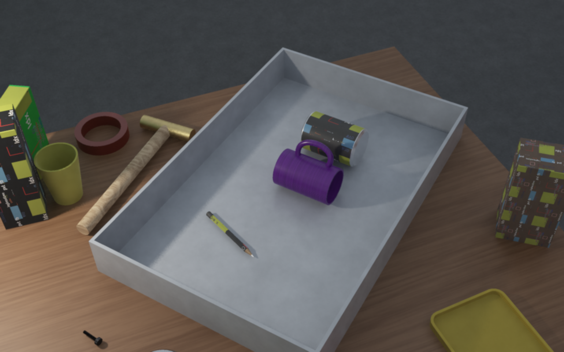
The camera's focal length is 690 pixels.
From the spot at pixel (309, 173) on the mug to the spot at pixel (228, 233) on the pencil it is 0.17m.
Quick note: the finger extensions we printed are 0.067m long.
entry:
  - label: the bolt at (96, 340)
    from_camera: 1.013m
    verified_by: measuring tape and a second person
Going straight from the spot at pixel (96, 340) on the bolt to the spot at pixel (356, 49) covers 1.891m.
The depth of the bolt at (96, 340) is 1.013m.
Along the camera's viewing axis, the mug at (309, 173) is 1.18m out.
